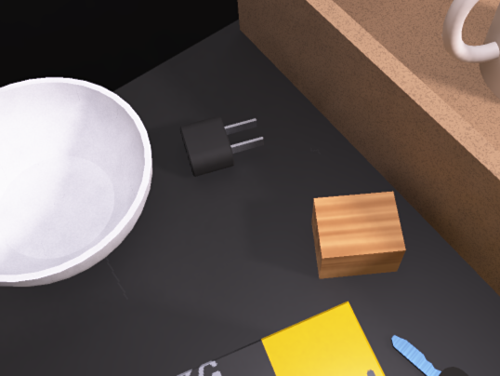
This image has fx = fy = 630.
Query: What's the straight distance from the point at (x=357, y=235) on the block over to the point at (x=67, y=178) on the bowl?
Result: 15.7 cm.
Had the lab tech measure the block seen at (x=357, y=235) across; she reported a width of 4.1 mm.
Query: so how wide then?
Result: It looks closer to 4.1 cm, so I'd double-check that 4.1 mm.
